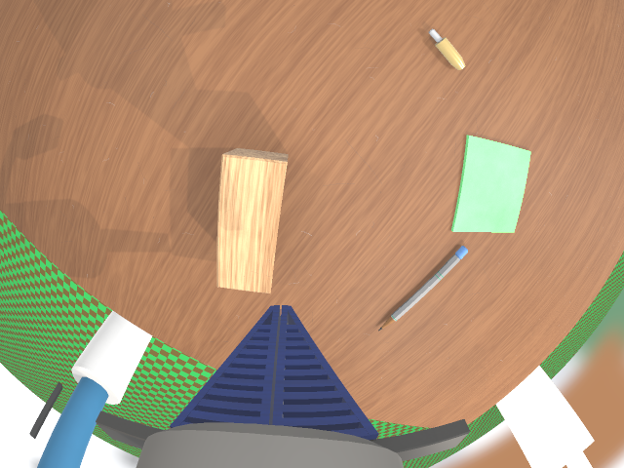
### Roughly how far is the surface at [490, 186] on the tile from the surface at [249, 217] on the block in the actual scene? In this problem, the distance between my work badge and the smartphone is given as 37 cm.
Approximately 20.3 cm.

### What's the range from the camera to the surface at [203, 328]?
Approximately 23.3 cm.

